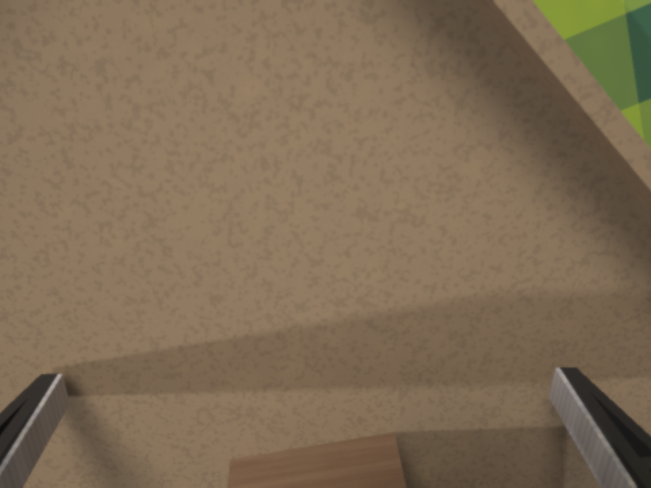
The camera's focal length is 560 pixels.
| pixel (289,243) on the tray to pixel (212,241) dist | 1.3 centimetres. |
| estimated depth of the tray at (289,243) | 9.2 centimetres. |
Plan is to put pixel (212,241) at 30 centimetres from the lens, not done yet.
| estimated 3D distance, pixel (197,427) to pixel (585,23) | 9.7 centimetres. |
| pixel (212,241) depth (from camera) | 9.1 centimetres. |
